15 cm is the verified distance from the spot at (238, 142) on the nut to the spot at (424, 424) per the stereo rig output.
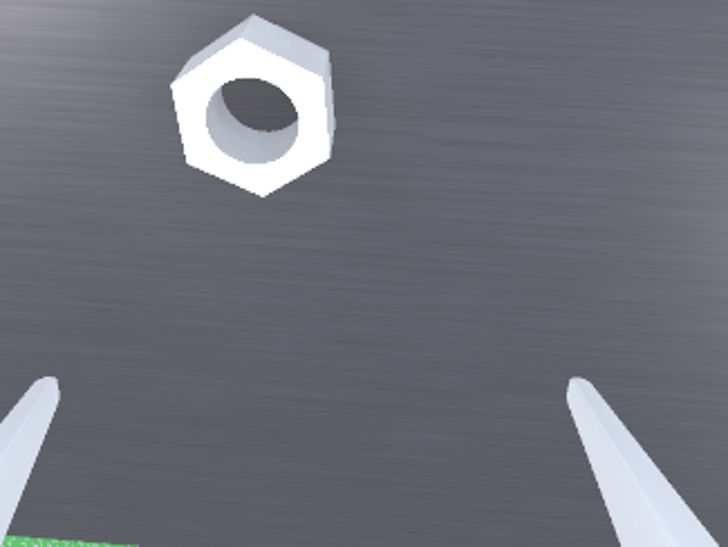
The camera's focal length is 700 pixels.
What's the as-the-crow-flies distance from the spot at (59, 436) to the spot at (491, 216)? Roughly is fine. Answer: 21 cm
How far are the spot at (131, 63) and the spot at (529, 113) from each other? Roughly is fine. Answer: 12 cm
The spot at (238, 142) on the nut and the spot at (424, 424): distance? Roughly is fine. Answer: 15 cm
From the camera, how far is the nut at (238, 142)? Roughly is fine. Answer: 21 cm
